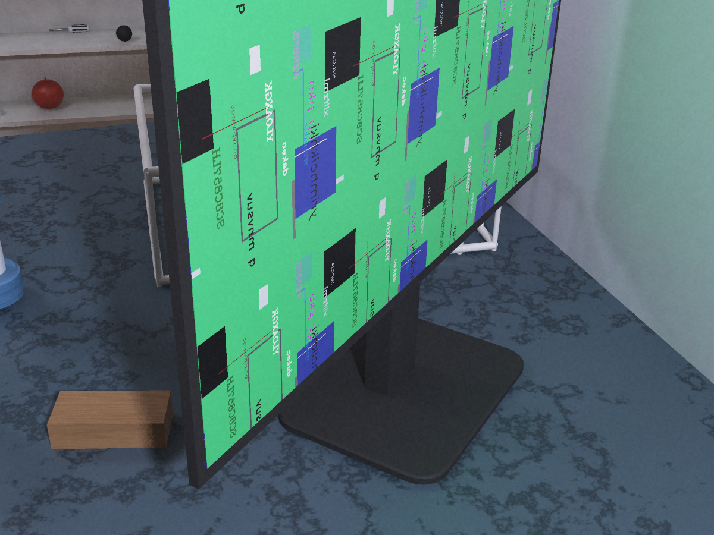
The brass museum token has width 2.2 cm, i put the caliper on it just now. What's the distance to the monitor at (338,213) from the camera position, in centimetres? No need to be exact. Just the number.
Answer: 63
